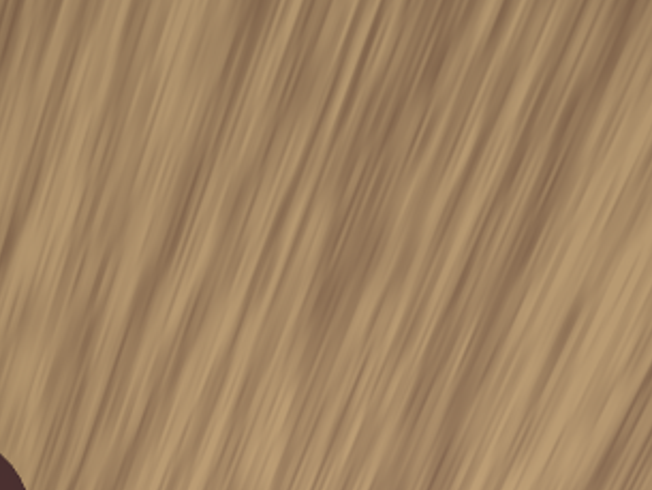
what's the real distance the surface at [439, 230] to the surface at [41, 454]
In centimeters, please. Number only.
9.3

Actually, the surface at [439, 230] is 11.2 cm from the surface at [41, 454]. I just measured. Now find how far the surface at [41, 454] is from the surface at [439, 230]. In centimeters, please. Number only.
11.2

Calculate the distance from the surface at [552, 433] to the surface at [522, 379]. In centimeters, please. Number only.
1.5

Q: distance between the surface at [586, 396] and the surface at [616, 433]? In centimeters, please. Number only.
1.2

